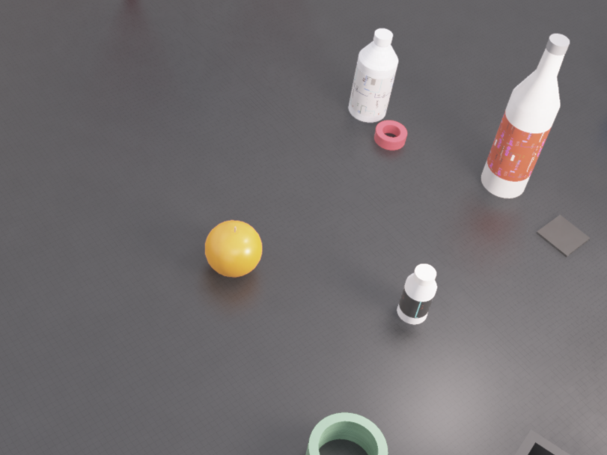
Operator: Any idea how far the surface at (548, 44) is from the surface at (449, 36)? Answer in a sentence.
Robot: It's about 0.5m.
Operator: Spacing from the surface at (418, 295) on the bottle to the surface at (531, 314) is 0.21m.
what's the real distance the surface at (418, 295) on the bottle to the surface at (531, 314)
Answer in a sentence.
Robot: I get 0.21m.
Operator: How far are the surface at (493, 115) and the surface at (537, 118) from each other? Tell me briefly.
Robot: 0.28m
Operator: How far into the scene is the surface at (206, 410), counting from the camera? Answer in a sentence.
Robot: The camera is 1.23m from the surface at (206, 410).
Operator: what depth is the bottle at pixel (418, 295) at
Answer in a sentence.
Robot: The camera is 1.32m from the bottle at pixel (418, 295).
